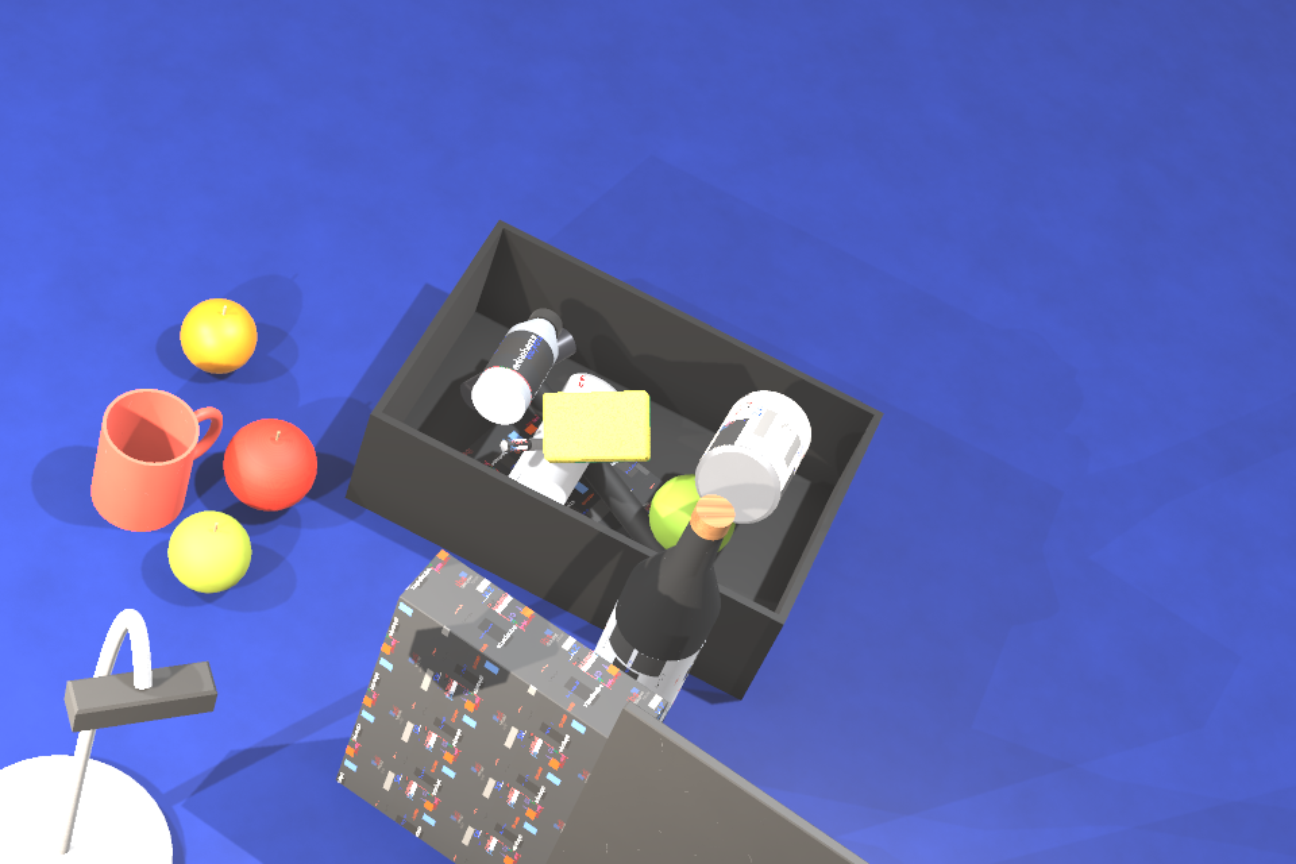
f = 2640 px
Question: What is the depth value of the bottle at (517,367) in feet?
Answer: 7.3

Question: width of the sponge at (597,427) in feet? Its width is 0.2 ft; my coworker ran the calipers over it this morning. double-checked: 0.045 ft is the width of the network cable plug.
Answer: 0.2

